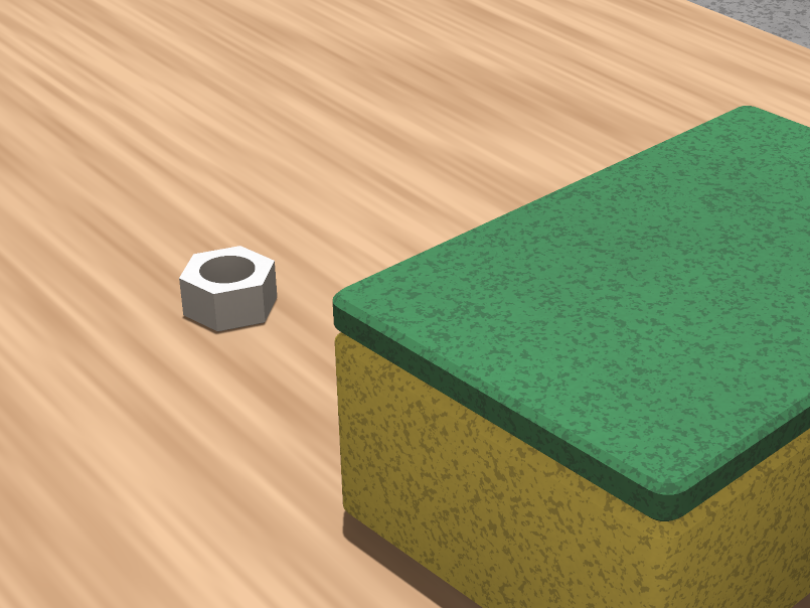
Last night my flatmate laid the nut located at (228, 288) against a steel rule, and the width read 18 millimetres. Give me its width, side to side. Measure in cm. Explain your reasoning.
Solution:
Physical size = 1.8 cm (from the question)
So the width is 1.8 cm.
